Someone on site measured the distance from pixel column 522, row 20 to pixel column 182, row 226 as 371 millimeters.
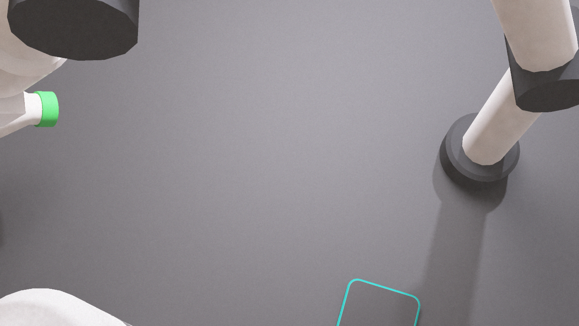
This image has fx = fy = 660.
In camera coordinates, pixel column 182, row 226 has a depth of 631 millimeters.
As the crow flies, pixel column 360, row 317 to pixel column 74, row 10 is 411 millimeters.
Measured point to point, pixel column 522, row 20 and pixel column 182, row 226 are 371 millimeters apart.
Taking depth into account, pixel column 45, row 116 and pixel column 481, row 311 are 418 millimeters apart.
